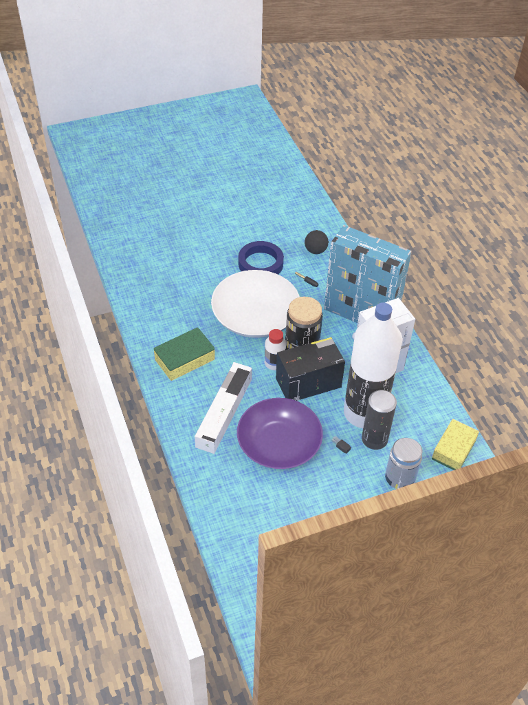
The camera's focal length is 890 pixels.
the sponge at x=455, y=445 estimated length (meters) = 0.09
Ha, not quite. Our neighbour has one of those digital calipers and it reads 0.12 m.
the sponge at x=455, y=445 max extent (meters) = 0.12
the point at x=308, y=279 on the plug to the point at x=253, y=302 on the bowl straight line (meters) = 0.18
